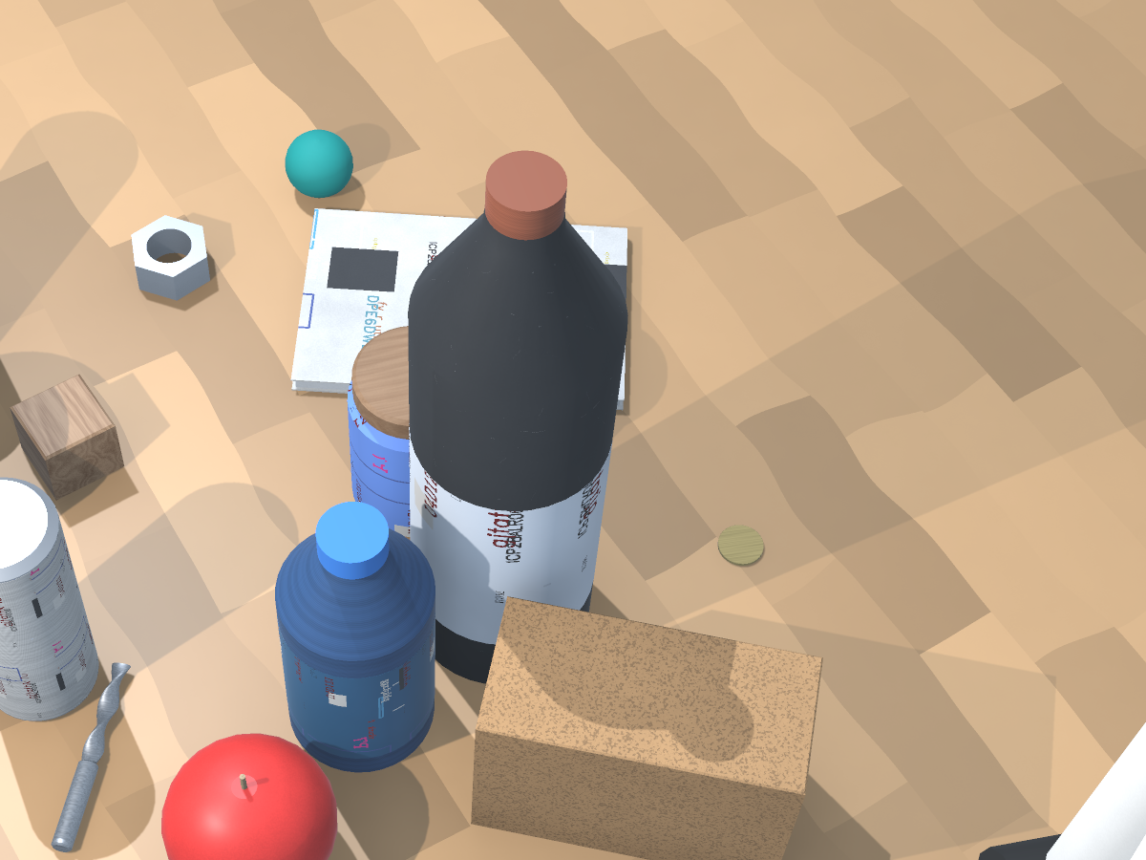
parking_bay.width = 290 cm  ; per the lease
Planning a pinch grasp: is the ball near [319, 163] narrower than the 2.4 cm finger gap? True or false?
false
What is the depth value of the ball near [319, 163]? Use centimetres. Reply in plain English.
Depth: 109.7 cm.
